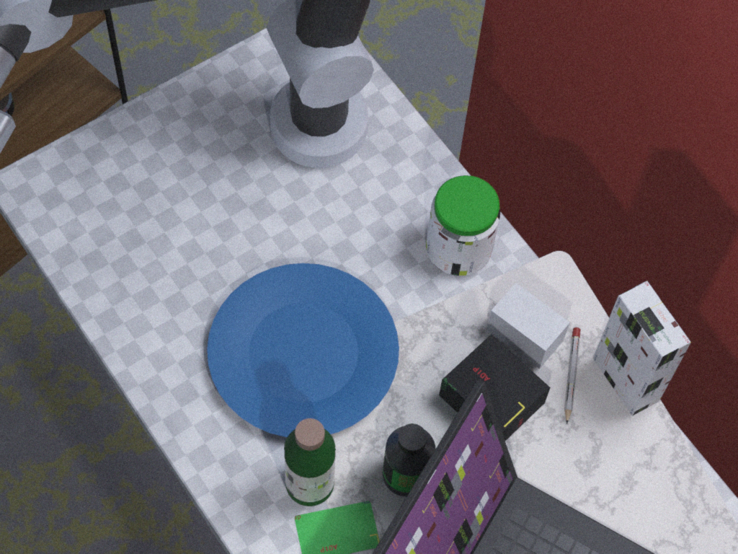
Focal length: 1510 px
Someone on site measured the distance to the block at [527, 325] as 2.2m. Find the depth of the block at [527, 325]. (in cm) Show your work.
Depth = 220.0 cm (from the question)
Answer: 220.0 cm
